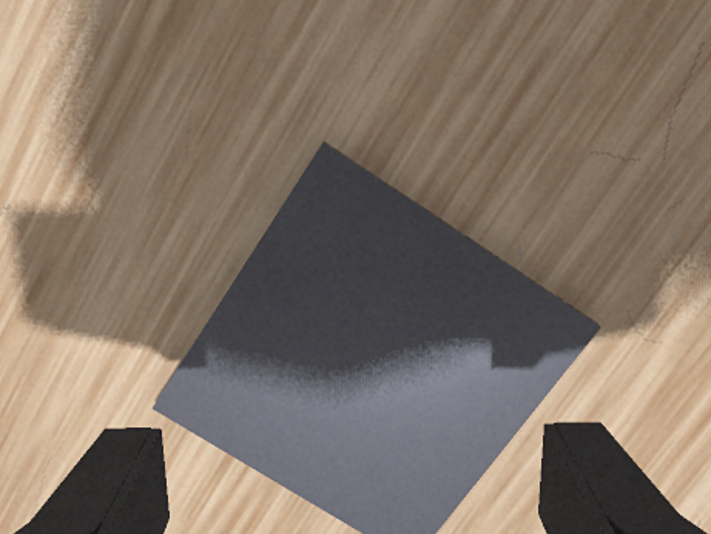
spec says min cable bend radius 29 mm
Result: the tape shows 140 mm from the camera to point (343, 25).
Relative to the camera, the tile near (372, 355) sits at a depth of 154 mm.
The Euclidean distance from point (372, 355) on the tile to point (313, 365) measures 13 mm.
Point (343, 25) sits 140 mm from the camera.
